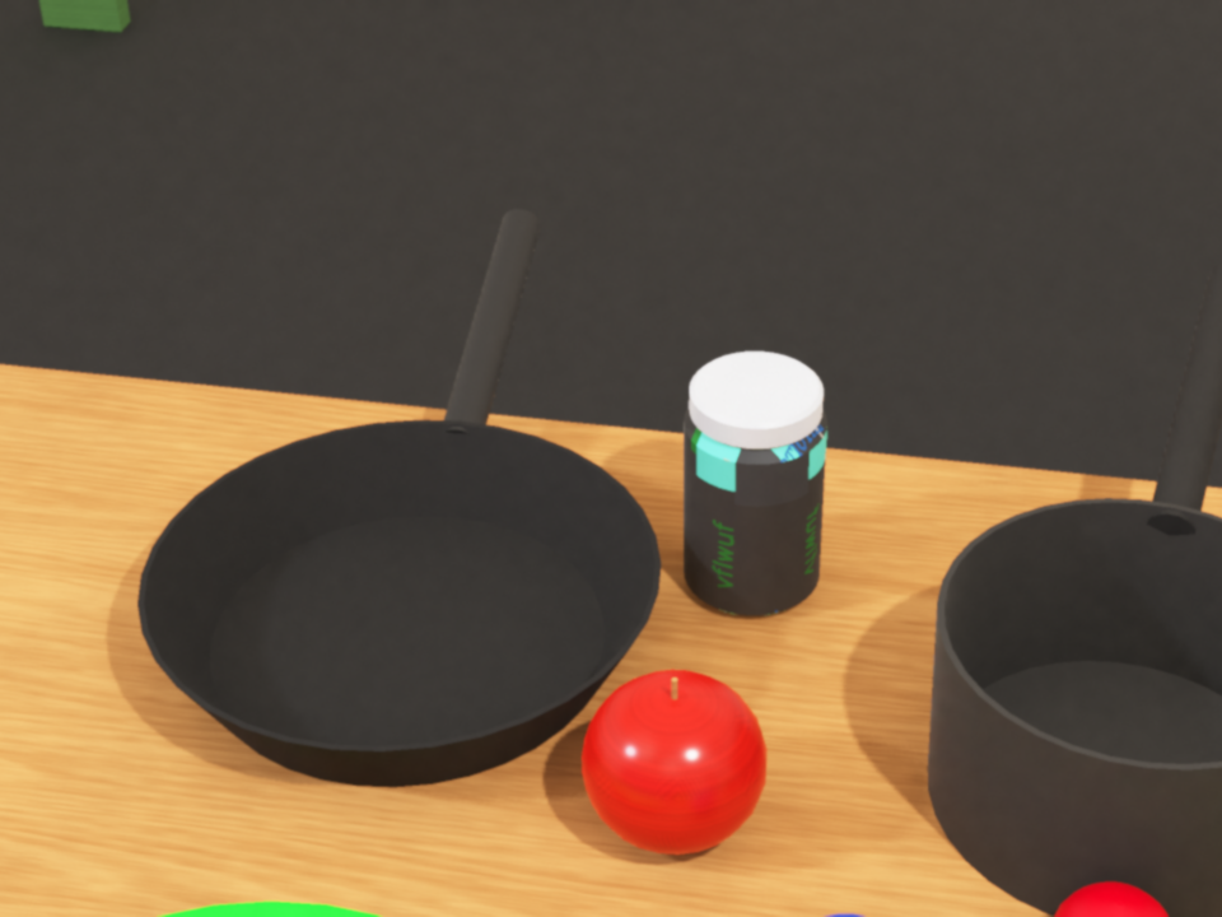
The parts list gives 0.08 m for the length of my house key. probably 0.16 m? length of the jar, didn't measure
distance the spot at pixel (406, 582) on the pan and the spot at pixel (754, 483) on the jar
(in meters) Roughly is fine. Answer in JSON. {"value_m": 0.19}
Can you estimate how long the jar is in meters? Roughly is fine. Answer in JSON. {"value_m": 0.13}
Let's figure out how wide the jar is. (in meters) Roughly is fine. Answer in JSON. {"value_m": 0.06}
